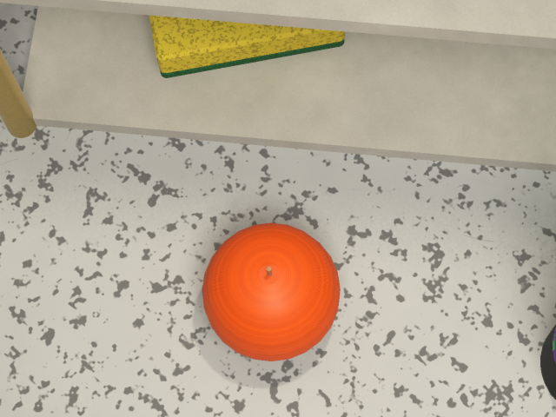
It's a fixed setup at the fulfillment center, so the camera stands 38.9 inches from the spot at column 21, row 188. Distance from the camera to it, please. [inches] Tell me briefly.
38.9 inches.
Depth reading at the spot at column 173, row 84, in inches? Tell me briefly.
39.3 inches from the camera.
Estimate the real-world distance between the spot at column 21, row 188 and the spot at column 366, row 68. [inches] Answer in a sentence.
I get 10.8 inches.
